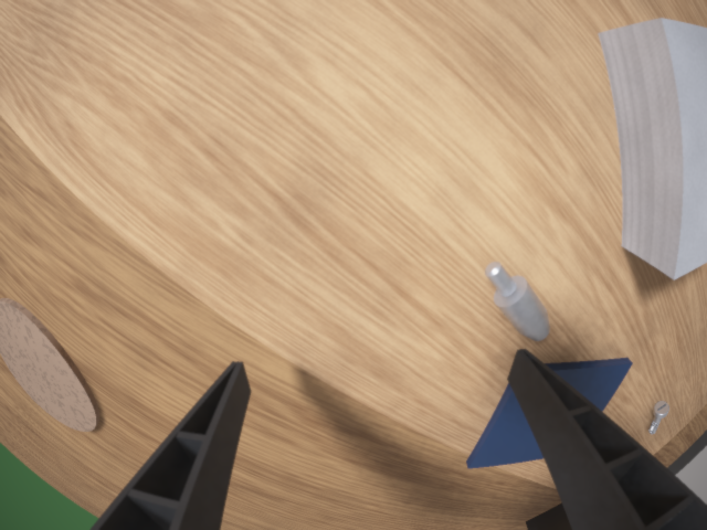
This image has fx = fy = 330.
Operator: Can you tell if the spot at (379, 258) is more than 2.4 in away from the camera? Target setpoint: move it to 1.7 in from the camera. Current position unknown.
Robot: Yes
